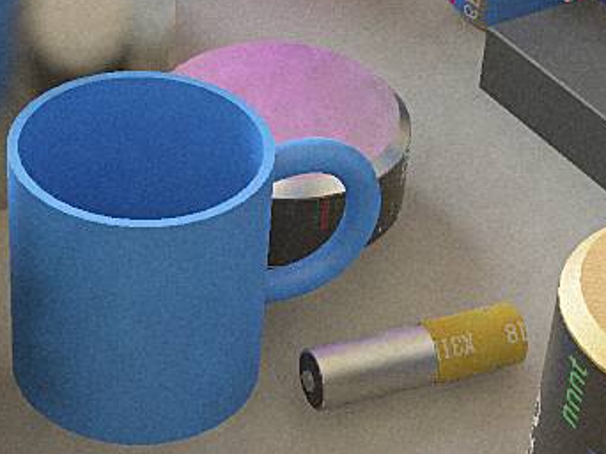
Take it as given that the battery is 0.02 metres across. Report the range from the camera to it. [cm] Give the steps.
Real span ≈ 2.0 cm (from the question)
Opposite edges: (406, 327), (420, 386)
Span in the image = √((420 - 406)² + (386 - 327)²) = 61 px
Focal length ≈ 2060 px
Distance from the camera = focal length × real span / span in the image = 2060 × 2.0 / 61 = 67.5 cm
